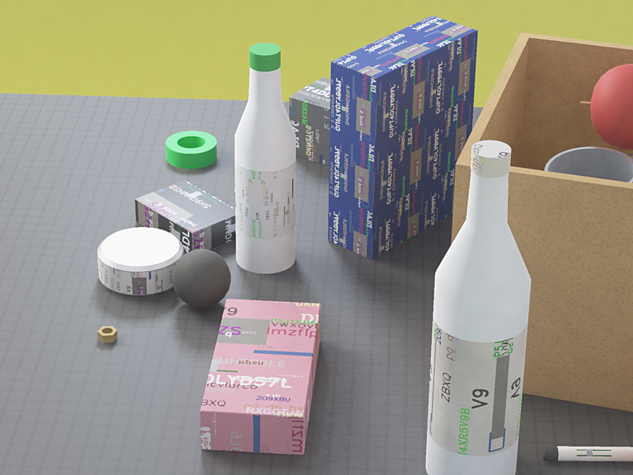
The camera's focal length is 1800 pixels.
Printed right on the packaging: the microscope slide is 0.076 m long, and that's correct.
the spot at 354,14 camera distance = 4.7 m
